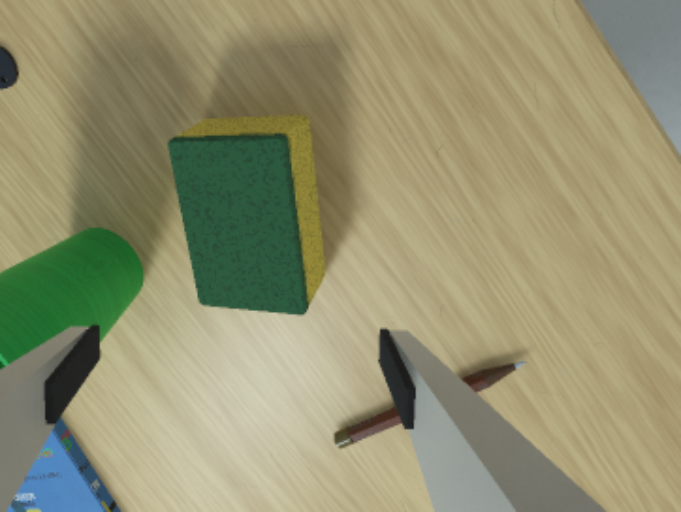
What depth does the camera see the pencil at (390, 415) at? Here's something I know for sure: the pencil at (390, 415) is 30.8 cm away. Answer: 30.8 cm.
